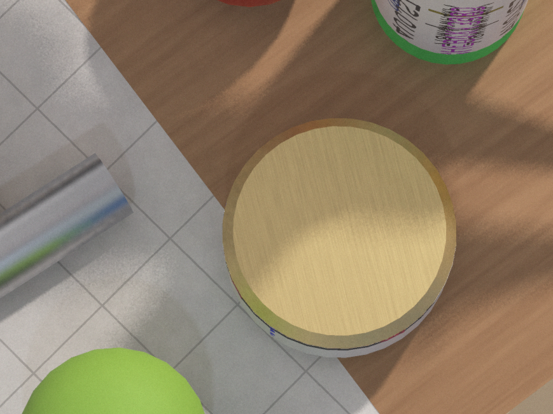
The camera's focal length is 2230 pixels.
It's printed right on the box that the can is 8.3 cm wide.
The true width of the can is 8.3 cm.
